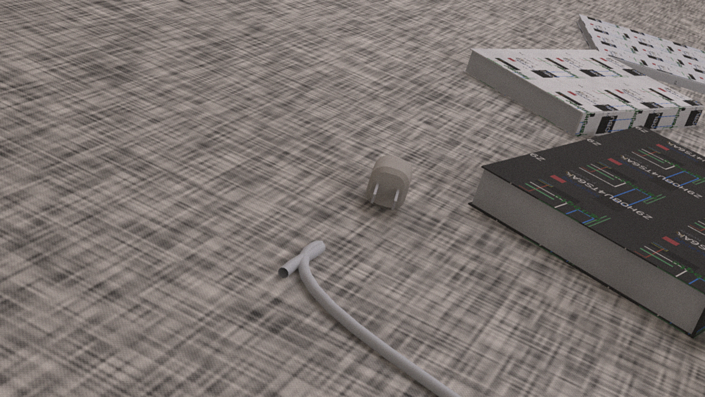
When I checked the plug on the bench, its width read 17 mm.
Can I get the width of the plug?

17 mm

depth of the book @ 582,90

646 mm

